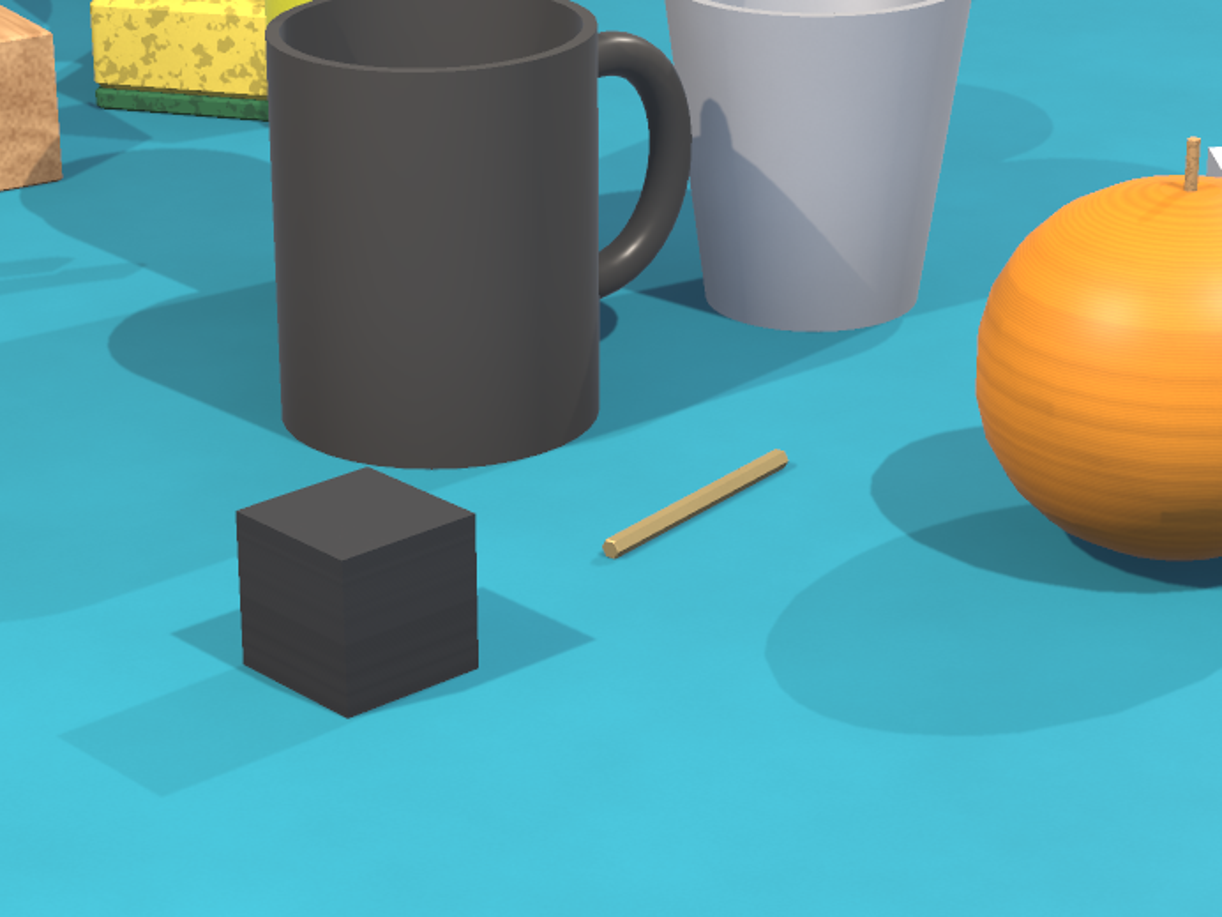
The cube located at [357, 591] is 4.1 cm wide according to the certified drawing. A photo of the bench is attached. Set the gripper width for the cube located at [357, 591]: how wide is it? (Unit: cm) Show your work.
True size = 4.1 cm (given)
There's nothing to calculate: the width is 4.1 cm.
